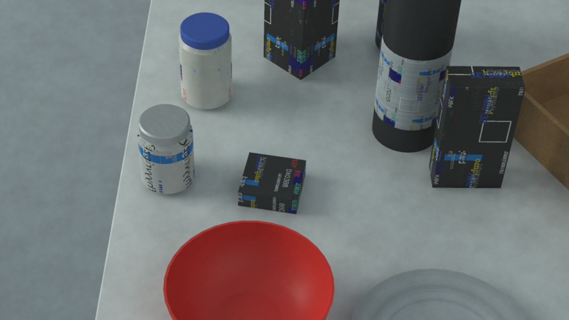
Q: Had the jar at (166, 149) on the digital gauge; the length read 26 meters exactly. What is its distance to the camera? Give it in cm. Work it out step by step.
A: 26 meters can't be right, so I'll go by the picture.
Actual size ≈ 11.2 cm
Edges: (163, 104), (168, 193)
Size in the image = √((168 − 163)² + (193 − 104)²) = 89 px
Focal length ≈ 1060 px
Depth = focal length × actual size / size in the image = 1060 × 11.2 / 89 = 133.4 cm
